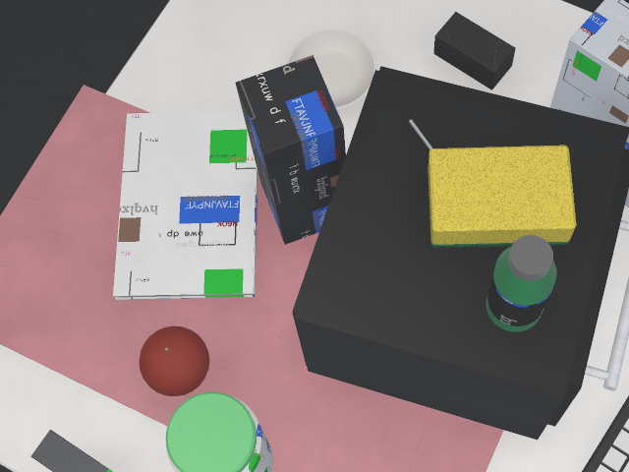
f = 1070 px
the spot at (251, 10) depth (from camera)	117.6 centimeters
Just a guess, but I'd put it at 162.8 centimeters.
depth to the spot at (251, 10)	117.6 centimeters
